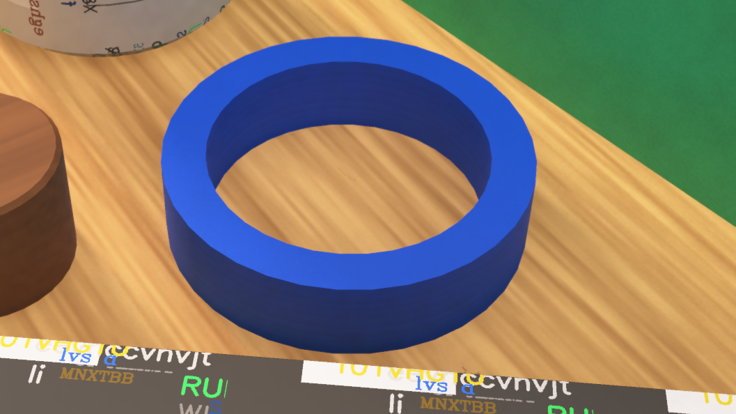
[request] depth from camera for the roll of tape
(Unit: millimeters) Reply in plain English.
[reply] Approximately 321 mm.
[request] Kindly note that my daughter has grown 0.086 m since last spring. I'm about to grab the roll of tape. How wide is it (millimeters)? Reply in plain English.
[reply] I'd say 95 mm.
